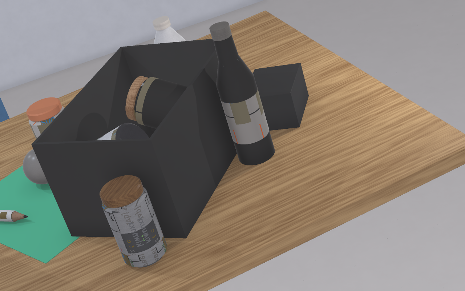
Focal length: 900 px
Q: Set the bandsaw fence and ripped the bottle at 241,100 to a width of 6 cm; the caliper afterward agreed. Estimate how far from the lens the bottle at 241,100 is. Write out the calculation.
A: Real span = 6.0 cm (given)
Endpoints: (220, 98), (257, 87)
Span in pixels = sqrt((257 - 220)**2 + (98 - 87)**2) = 39 px
Distance = focal length * real span / span in pixels = 900 * 6.0 / 39 = 138.5 cm
